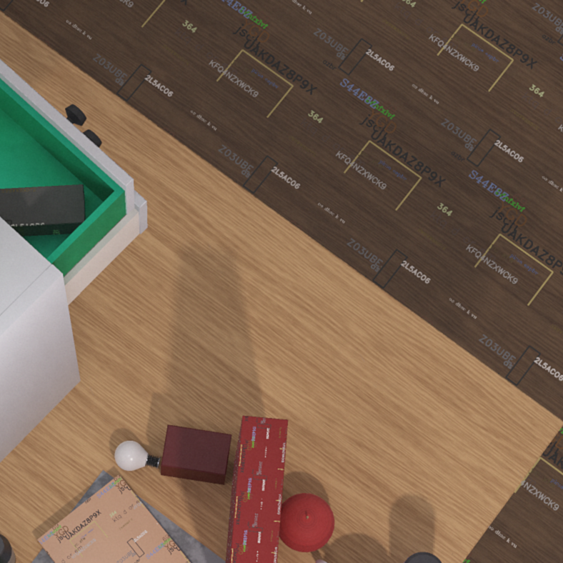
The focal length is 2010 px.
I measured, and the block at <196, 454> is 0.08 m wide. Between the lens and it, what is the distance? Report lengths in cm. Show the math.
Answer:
True span = 8.0 cm (your figure)
Edges: (164, 449), (227, 459)
Span in the image = √((227 − 164)² + (459 − 449)²) = 64 px
Distance from the camera = focal length × true span / span in the image = 2010 × 8.0 / 64 = 251.2 cm
